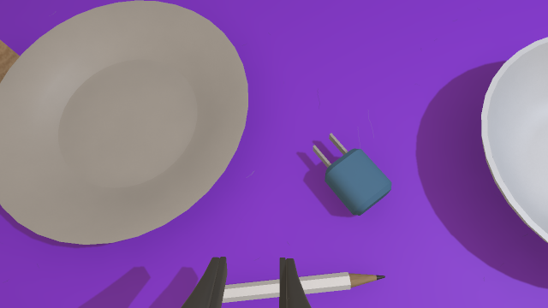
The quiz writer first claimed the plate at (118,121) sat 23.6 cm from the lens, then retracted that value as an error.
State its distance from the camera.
around 24.5 cm
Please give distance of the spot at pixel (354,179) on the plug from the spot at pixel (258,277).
around 7.8 cm
